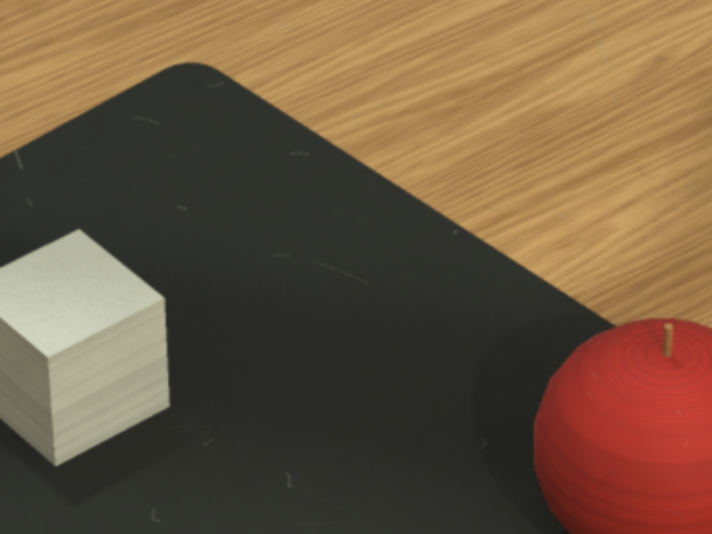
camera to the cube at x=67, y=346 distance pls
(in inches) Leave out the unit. 47.1
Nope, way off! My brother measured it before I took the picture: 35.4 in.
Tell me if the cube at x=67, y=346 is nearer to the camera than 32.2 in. No.
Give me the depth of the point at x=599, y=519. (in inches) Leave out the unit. 34
